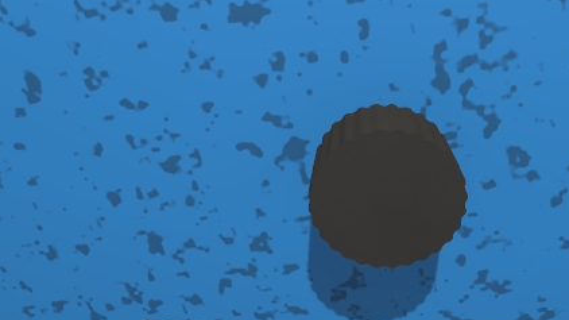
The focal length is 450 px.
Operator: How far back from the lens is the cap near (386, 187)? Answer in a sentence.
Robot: The camera is separated from the cap near (386, 187) by 131mm.
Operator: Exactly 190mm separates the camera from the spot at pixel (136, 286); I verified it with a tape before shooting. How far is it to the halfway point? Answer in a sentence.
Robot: Going by the figure you gave, it's 95mm.
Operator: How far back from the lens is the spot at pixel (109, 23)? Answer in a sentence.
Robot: In camera coordinates, the spot at pixel (109, 23) has a depth of 145mm.
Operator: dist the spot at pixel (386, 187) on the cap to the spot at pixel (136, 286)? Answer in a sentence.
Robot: A string stretched from the spot at pixel (386, 187) on the cap to the spot at pixel (136, 286) would measure 114mm.
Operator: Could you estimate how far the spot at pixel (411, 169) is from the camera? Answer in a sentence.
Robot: Along the camera's viewing axis, the spot at pixel (411, 169) is 127mm out.
